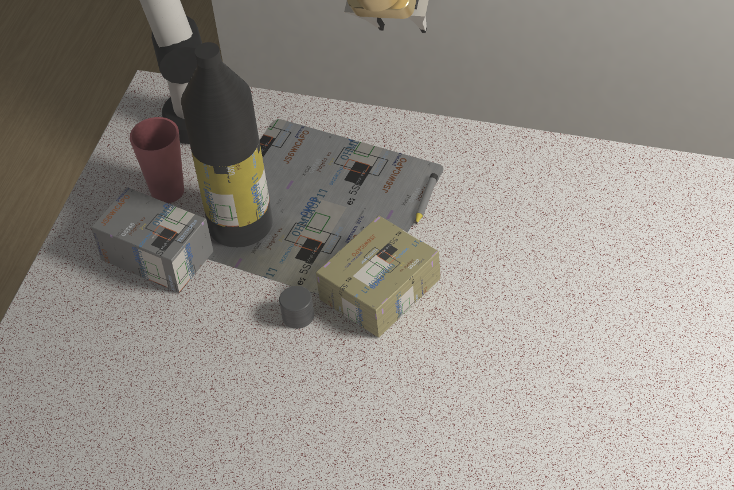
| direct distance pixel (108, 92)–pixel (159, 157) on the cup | 1.5 metres |
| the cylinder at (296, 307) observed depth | 2 metres |
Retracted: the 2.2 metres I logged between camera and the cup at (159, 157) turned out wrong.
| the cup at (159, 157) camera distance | 2.1 metres |
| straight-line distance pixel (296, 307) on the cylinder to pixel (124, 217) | 0.3 metres |
